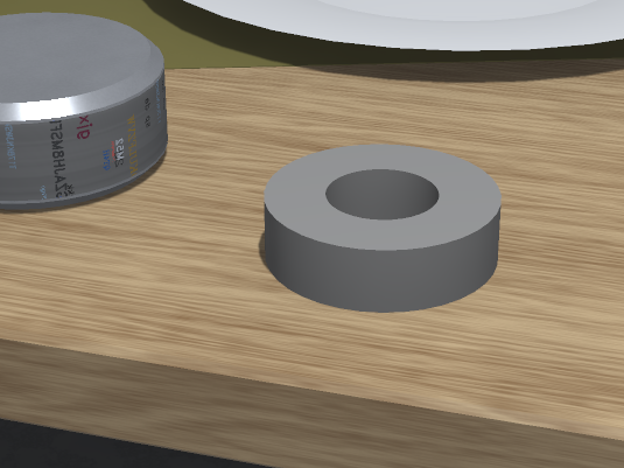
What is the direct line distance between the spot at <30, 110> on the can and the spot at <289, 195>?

about 8.2 cm

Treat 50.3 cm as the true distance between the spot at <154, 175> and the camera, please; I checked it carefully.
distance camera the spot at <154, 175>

50.3 cm

